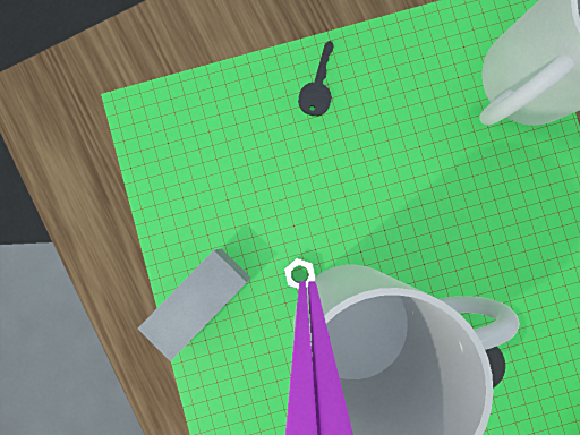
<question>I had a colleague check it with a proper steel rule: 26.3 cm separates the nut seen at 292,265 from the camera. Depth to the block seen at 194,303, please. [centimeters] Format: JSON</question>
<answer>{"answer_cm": 24.6}</answer>
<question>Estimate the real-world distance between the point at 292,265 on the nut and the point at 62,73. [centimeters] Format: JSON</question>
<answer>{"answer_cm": 22.3}</answer>
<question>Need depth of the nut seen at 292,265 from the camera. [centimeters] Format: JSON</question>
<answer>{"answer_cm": 26.3}</answer>
